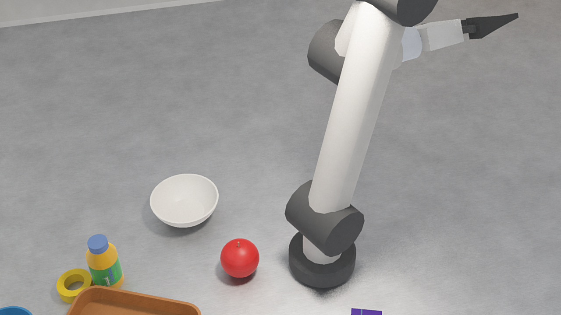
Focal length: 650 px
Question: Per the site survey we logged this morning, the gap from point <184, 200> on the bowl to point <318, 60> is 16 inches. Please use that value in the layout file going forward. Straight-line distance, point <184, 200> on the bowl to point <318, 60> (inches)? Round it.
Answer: 16

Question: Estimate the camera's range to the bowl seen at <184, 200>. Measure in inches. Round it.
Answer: 47

